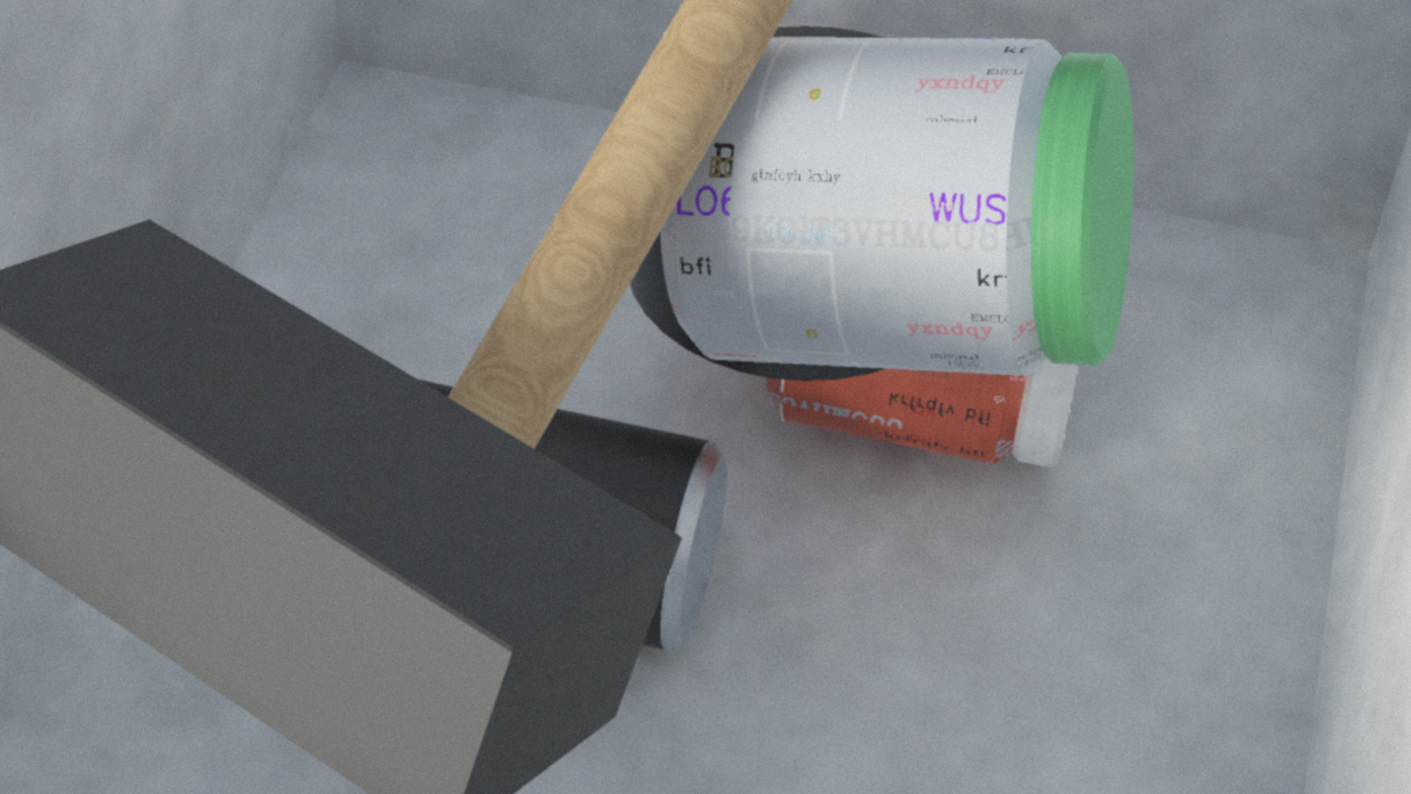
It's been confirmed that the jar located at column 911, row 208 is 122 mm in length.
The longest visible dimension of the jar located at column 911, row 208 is 122 mm.
